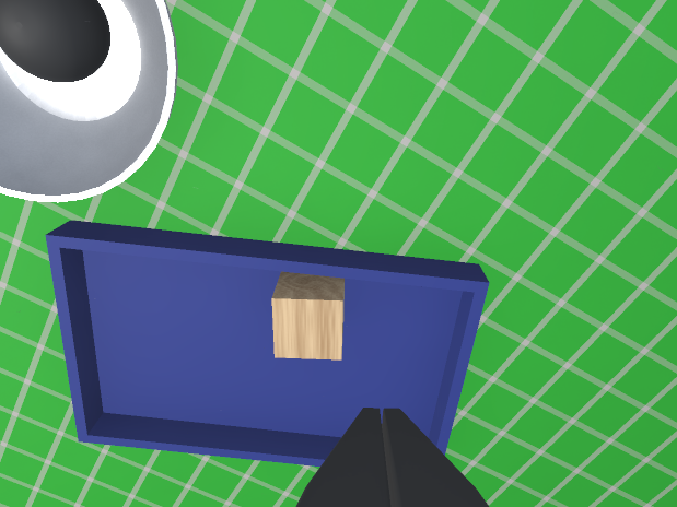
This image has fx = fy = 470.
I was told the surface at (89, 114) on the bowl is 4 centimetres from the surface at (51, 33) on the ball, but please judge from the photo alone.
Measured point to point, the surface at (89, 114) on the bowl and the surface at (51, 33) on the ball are 6 centimetres apart.
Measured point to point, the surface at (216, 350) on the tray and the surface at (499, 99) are 21 centimetres apart.
